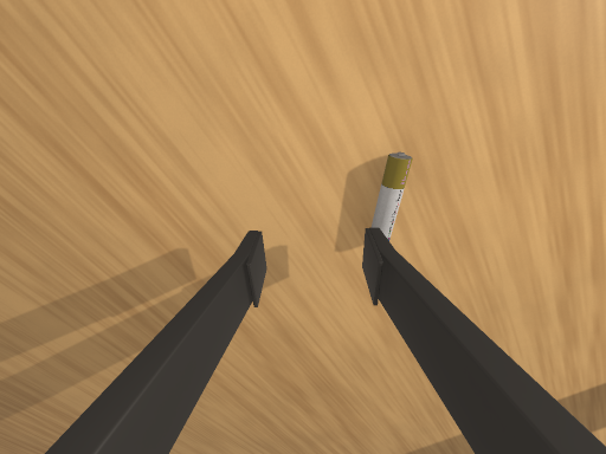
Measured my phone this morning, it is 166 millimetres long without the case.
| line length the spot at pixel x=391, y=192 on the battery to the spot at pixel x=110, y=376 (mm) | 263 |
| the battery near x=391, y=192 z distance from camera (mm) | 117 |
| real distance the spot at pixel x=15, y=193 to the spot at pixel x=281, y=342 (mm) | 176 |
